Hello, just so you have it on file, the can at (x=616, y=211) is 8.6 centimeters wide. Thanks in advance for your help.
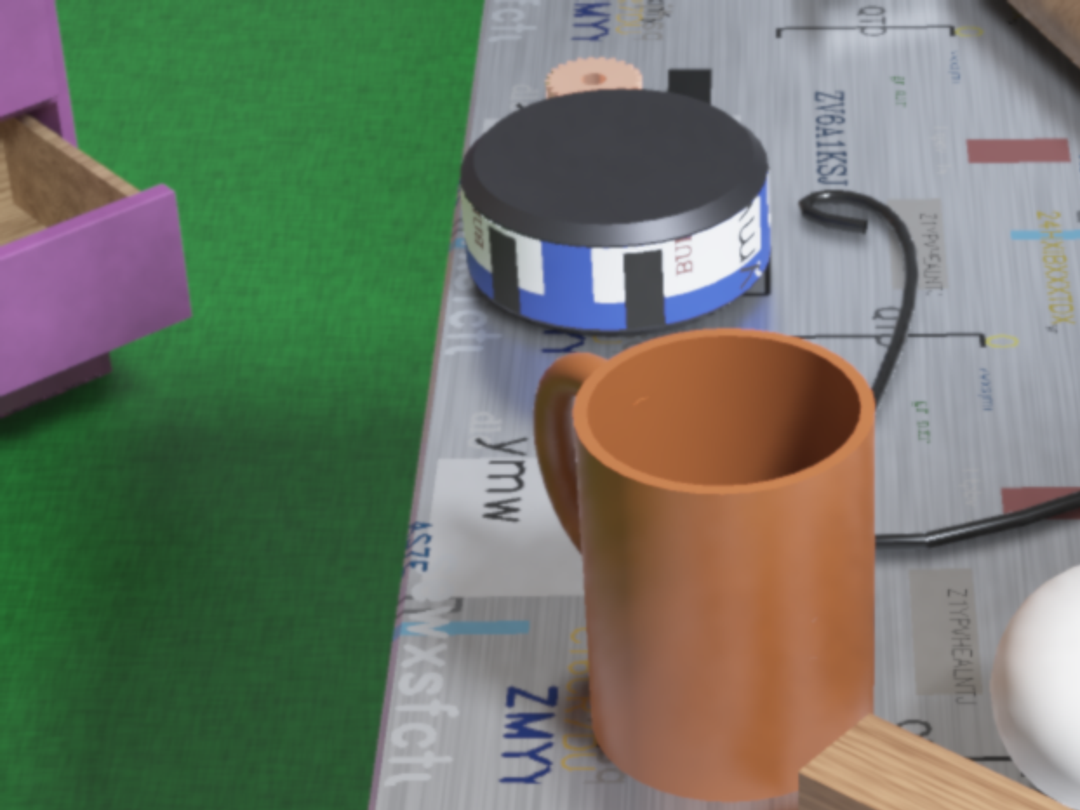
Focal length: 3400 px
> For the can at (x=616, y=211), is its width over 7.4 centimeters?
yes
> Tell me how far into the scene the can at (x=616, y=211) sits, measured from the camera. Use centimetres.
94 centimeters from the camera.
